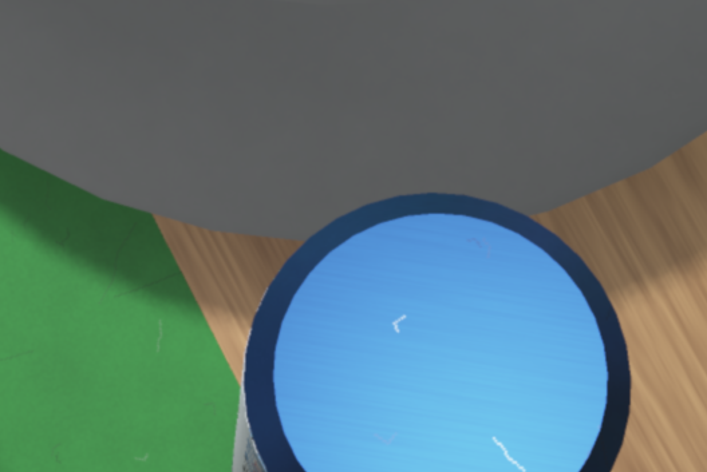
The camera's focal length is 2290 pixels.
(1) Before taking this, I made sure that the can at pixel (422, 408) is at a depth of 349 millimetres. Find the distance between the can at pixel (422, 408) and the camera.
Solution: 349 millimetres
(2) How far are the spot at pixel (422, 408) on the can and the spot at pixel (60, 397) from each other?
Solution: 167 millimetres
